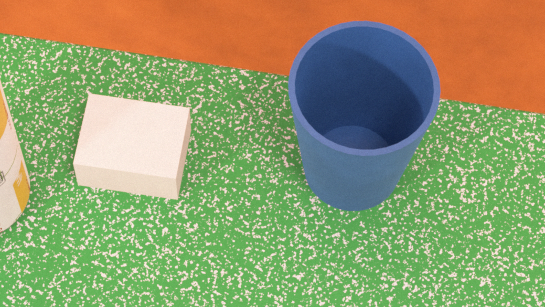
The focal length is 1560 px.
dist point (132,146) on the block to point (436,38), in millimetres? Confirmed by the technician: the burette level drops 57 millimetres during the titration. 448 millimetres
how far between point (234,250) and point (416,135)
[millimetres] 121 millimetres
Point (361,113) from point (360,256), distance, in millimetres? 72 millimetres
